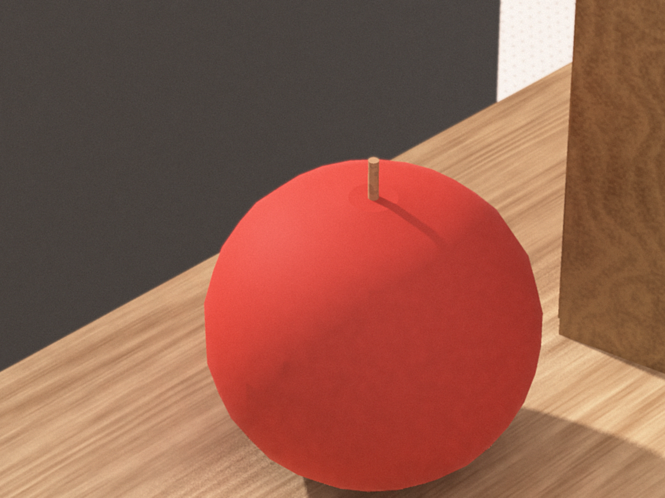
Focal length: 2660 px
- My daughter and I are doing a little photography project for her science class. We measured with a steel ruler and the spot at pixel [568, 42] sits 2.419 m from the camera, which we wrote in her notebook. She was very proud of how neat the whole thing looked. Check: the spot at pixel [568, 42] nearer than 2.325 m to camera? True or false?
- False.
